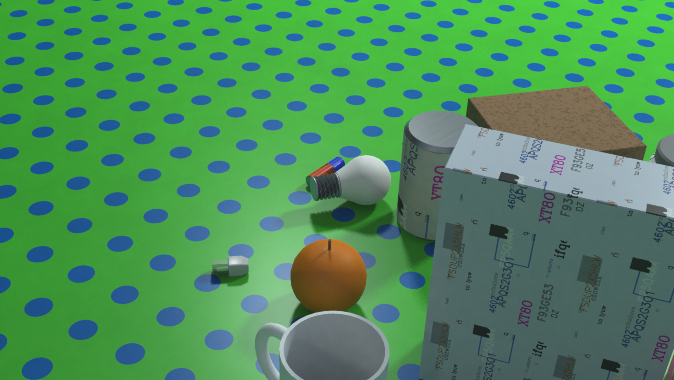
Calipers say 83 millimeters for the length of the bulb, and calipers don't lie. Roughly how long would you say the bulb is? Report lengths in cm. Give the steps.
Actual size = 8.3 cm (as stated)
Answer: 8.3 cm
